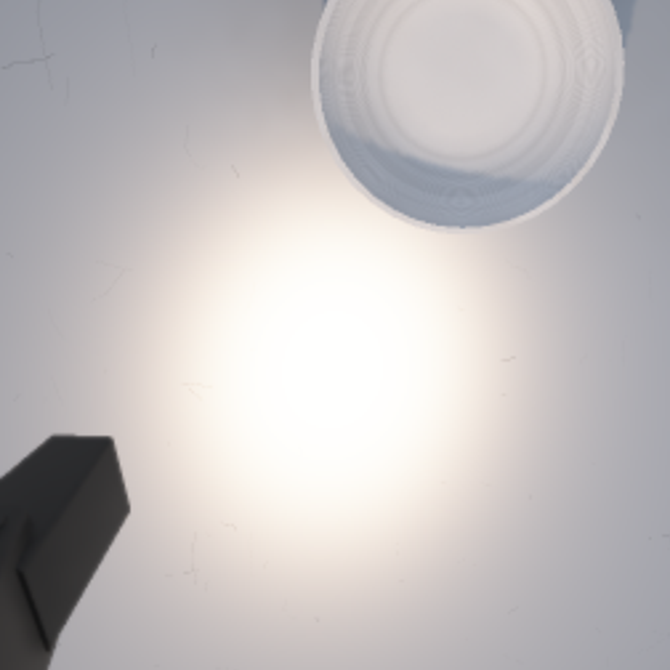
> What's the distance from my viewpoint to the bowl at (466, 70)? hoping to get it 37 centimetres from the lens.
28.4 centimetres
